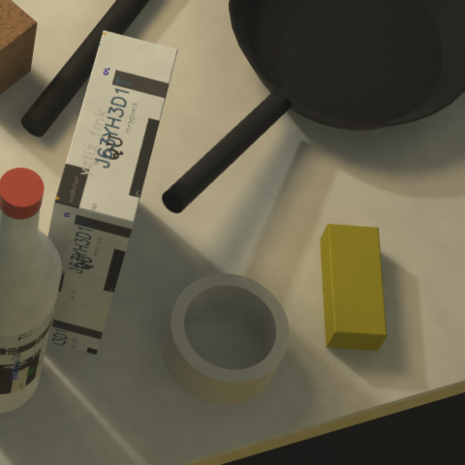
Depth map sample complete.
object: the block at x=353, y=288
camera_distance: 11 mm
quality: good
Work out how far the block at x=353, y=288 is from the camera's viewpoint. Roughly 1345 mm. The 11 mm figure must have the wrong number or unit.
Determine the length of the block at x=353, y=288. I'd put the block at x=353, y=288 at 108 mm.
